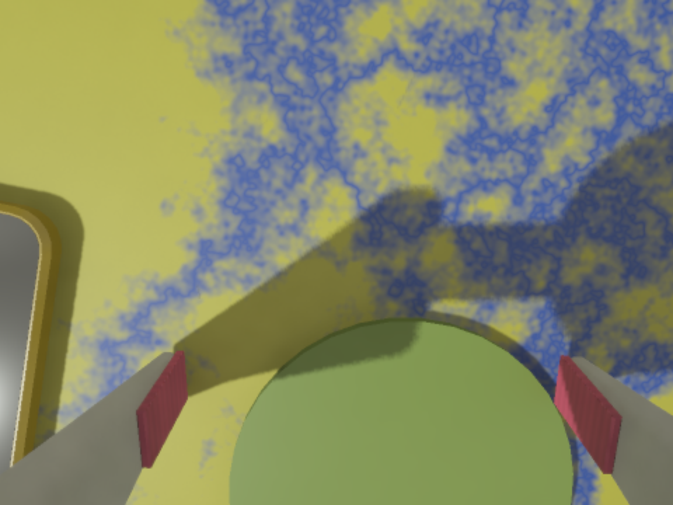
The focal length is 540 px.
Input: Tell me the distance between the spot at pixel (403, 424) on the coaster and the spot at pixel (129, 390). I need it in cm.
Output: 6.7
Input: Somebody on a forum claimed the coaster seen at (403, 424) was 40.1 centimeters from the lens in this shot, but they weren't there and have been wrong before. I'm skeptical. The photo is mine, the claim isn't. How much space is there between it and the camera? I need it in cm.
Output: 13.8
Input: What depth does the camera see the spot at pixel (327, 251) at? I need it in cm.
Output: 13.6
